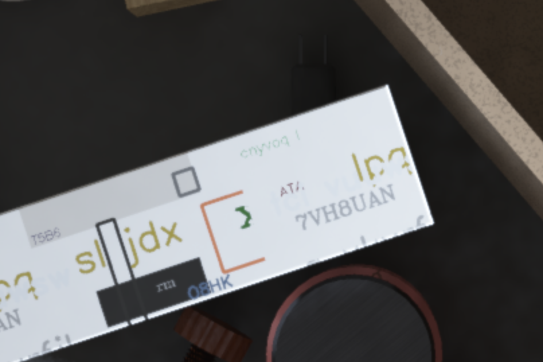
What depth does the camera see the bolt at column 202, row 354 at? 121.6 centimeters
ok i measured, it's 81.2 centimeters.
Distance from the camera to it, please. 81.2 centimeters
